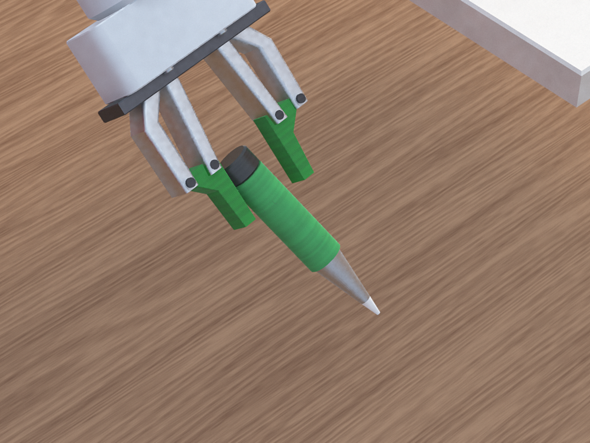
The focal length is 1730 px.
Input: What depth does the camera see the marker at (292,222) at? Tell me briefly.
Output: Approximately 78.9 centimeters.
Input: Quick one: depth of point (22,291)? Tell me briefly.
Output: 201.8 centimeters.
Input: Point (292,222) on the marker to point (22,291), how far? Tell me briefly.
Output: ~127.2 centimeters
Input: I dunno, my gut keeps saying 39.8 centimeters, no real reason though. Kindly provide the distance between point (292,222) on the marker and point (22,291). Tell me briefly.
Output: Straight line: 127.2 centimeters.
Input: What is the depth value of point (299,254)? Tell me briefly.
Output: The camera is 79.8 centimeters from point (299,254).
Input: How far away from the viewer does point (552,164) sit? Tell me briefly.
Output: That's 218.1 centimeters.
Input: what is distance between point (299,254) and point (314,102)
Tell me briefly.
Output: Somewhere around 147.3 centimeters.
